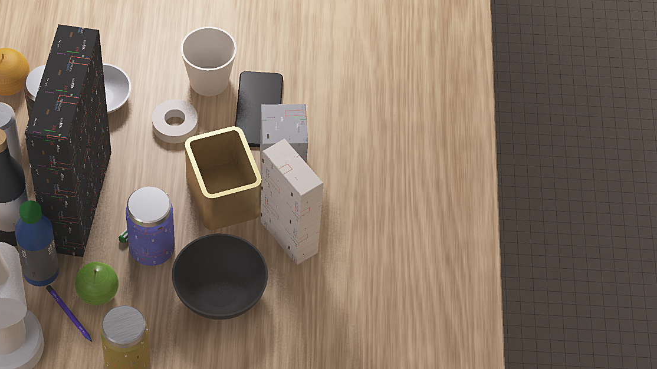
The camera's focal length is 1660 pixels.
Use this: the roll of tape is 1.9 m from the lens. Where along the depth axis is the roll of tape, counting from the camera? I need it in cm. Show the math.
Distance from the camera = 190.0 cm (your figure)
There's nothing to calculate: the depth is 190.0 cm.
